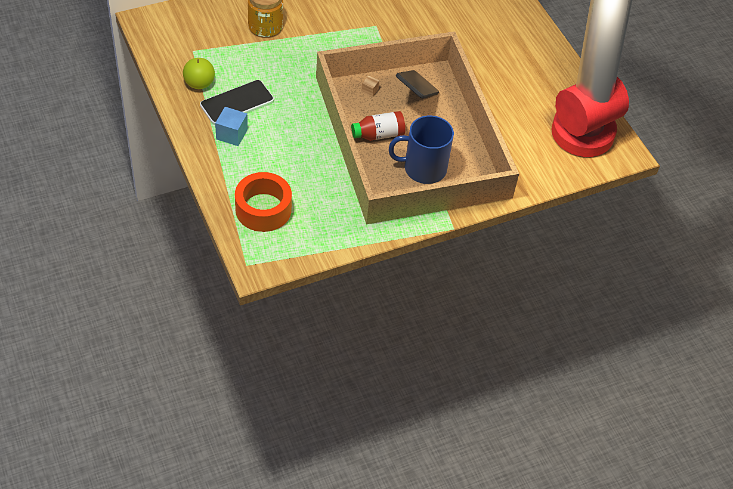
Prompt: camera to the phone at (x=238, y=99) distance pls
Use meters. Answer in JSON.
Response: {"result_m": 2.42}

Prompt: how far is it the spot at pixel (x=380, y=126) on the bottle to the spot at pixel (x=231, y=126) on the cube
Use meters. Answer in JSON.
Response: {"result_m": 0.29}

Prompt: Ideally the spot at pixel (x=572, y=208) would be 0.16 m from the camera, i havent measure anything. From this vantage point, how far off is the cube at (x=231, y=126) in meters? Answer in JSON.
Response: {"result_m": 2.32}

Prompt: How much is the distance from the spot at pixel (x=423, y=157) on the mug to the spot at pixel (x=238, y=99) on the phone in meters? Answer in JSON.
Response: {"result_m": 0.42}

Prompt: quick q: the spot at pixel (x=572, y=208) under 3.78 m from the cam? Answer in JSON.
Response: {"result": true}

